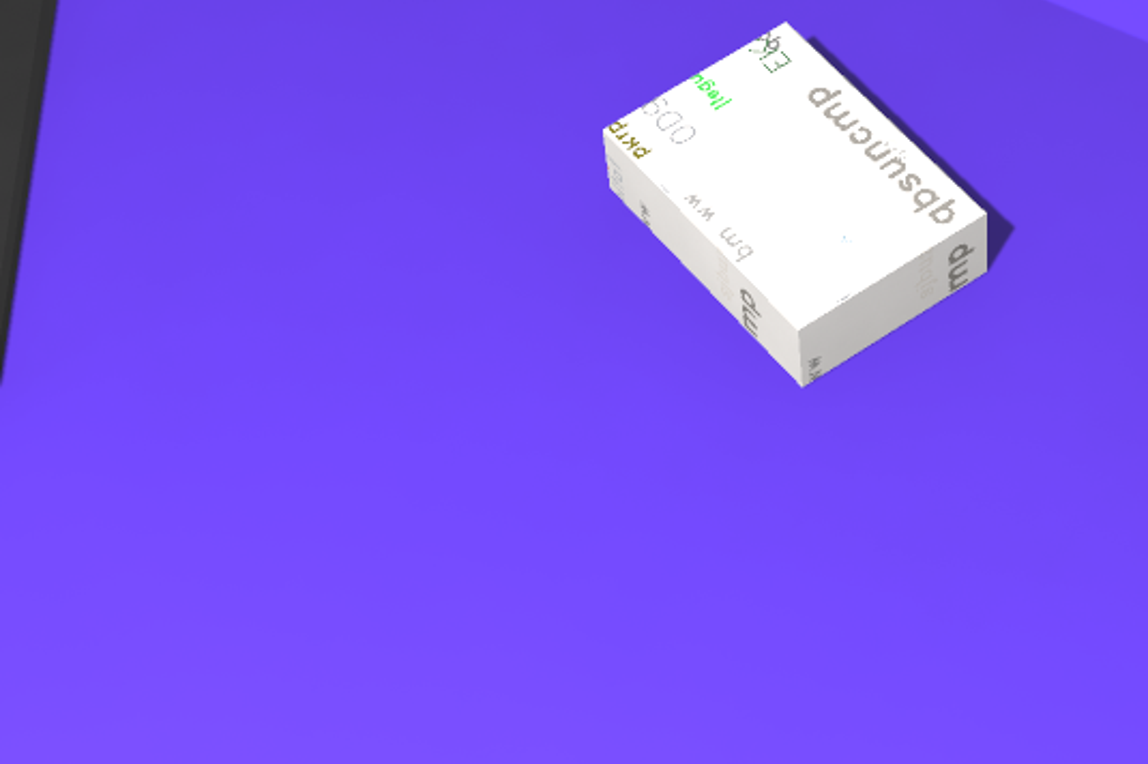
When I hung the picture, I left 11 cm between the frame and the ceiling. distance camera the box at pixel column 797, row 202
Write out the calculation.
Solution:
True span ≈ 9.7 cm
Edges: (684, 82), (911, 318)
Span in pixels = sqrt((911 - 684)^2 + (318 - 82)^2) = 327 px
Focal length ≈ 3810 px
Distance = focal length * true span / span in pixels = 3810 * 9.7 / 327 = 113.0 cm
